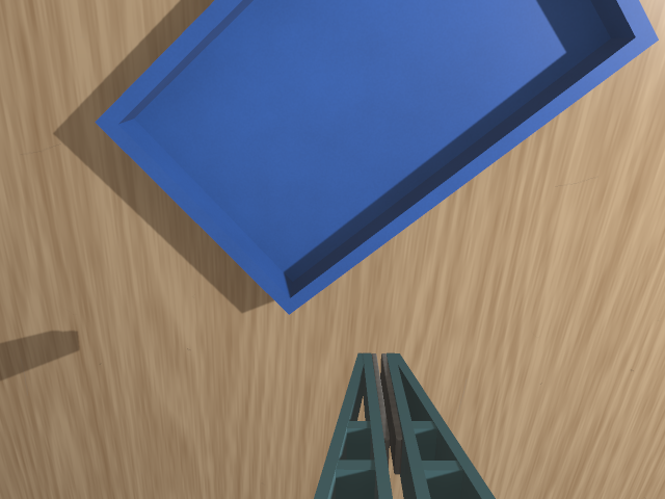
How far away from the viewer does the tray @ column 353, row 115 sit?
16.7 cm
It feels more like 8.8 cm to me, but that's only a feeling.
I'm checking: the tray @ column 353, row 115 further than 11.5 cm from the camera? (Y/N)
Y
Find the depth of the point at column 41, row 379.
21.6 cm
